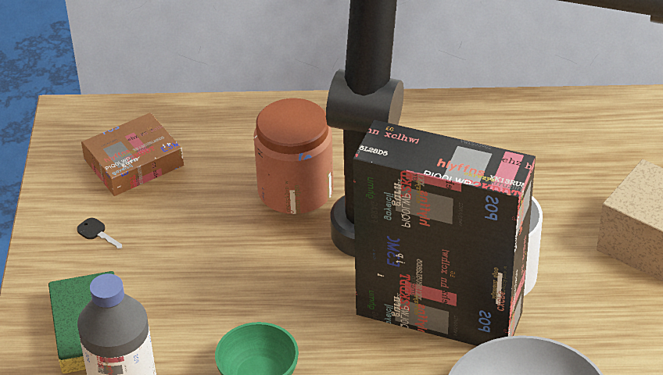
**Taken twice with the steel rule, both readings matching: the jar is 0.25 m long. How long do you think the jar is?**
The true length of the jar, not its pixel size, is 0.25 m.

